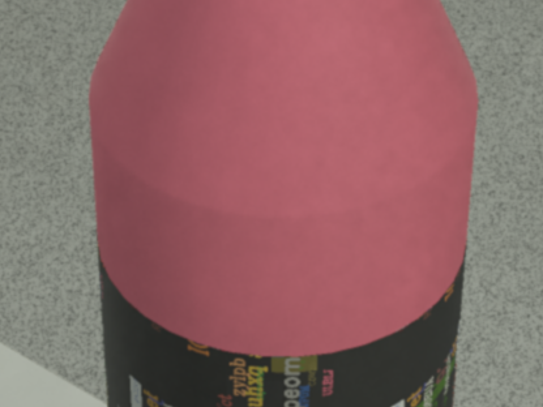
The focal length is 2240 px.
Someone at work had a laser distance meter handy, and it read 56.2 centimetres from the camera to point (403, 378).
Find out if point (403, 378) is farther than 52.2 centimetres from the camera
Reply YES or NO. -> YES
